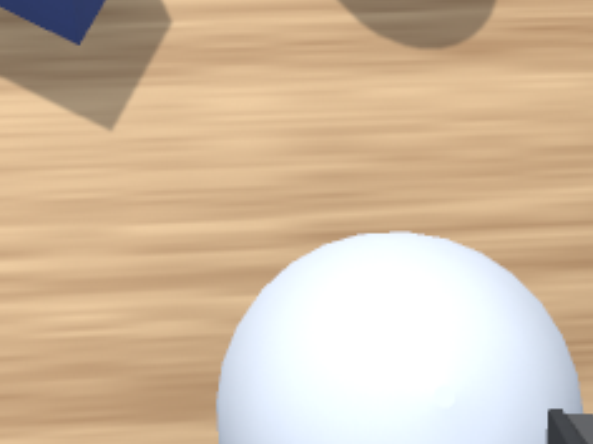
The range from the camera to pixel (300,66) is 9.8 in.
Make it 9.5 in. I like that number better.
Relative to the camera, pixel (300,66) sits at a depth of 9.8 in.
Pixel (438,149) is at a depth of 9.8 in.
